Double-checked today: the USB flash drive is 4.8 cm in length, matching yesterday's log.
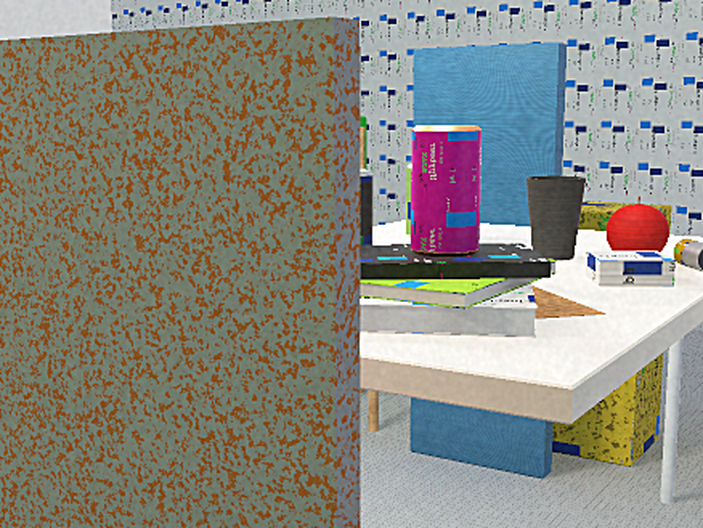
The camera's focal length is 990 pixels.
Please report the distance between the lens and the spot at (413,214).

around 95.4 cm

